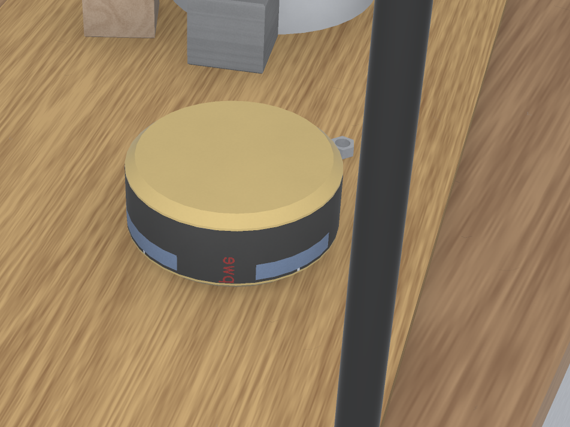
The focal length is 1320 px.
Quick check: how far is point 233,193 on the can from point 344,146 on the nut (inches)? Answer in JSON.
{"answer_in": 4}
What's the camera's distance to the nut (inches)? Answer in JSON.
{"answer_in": 23}
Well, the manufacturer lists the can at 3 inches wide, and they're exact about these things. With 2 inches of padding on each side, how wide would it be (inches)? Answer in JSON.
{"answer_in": 7}
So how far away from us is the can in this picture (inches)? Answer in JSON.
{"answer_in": 18}
